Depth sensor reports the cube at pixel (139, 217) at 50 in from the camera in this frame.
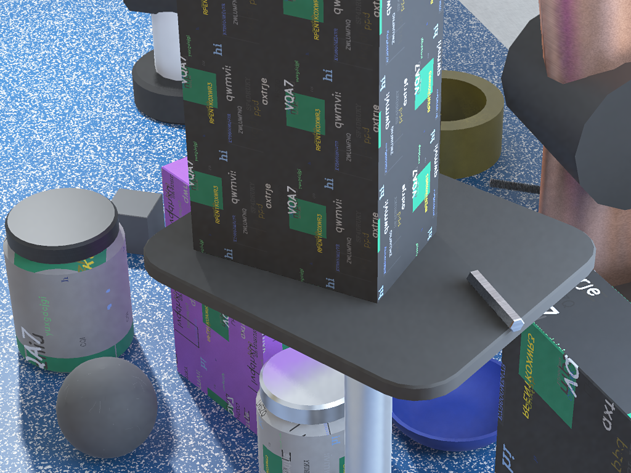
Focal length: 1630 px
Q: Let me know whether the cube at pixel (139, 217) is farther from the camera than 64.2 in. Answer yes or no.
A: no
